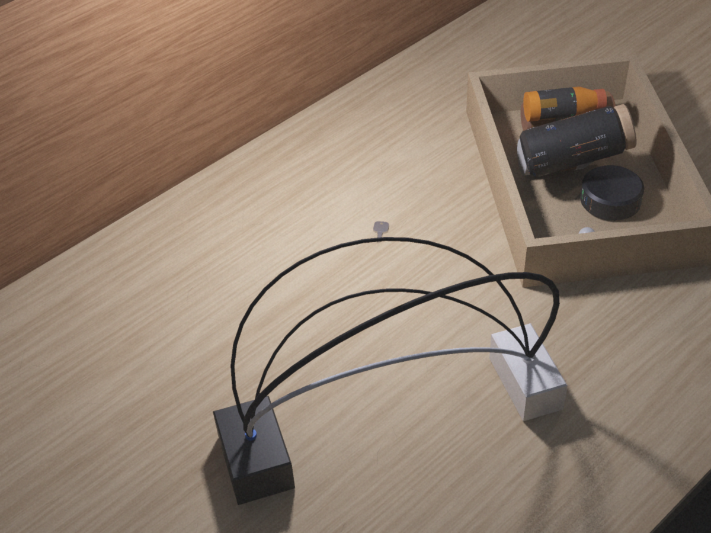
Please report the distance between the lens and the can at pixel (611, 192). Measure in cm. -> 146.6 centimeters
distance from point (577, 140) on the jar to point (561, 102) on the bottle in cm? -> 11.8 centimeters
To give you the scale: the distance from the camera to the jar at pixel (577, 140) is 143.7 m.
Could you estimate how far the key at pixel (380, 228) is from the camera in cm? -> 148.4 centimeters
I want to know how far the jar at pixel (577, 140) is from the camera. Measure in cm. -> I think there's been a mix-up: it looks like 143.7 centimeters, not 143.7 m.
